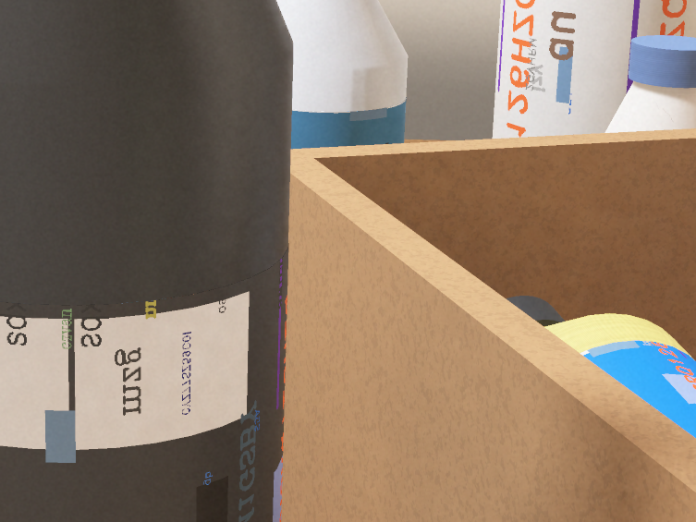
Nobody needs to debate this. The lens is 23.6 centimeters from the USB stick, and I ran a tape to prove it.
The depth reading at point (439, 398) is 38.2 centimeters.
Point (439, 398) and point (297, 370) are 10.4 centimeters apart.
